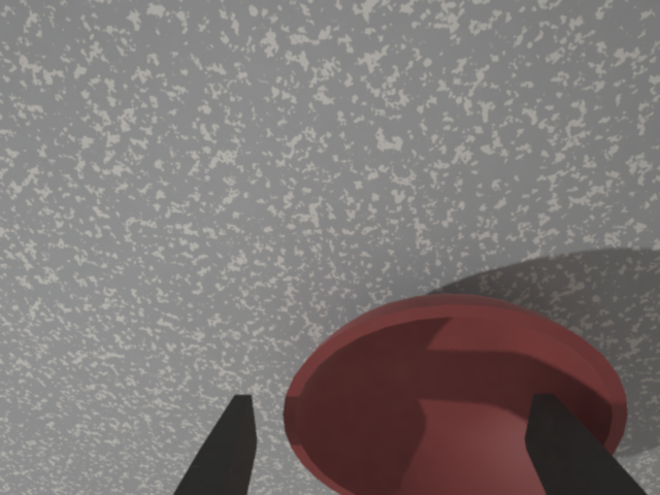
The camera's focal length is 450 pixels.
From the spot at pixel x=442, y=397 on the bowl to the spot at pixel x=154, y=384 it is 87mm.
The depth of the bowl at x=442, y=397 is 126mm.
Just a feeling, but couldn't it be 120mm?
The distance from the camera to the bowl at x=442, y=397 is 126mm.
